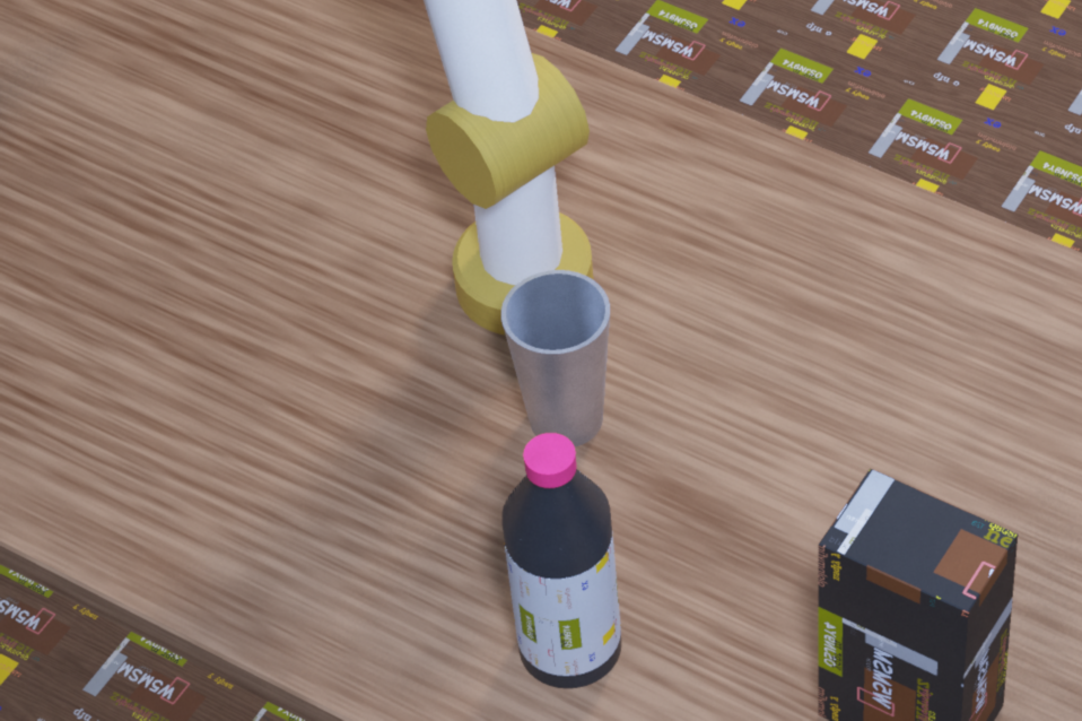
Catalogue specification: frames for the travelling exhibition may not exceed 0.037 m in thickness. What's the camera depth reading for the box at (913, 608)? About 1.75 m
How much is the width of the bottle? About 0.06 m
